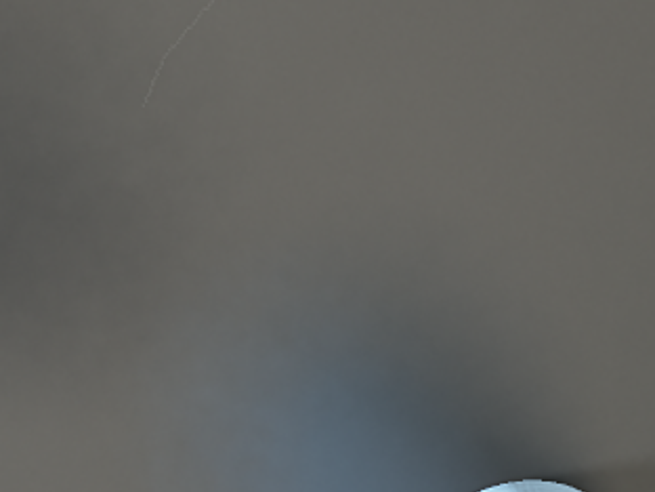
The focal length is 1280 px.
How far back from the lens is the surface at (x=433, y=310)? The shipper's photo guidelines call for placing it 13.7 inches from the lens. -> 10.8 inches.
